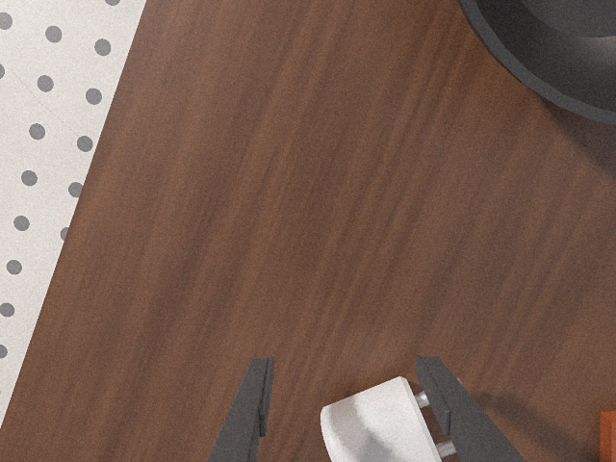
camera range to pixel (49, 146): 17.2 cm
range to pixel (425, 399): 17.1 cm
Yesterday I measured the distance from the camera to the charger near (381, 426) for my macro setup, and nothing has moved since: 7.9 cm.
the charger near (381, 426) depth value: 7.9 cm
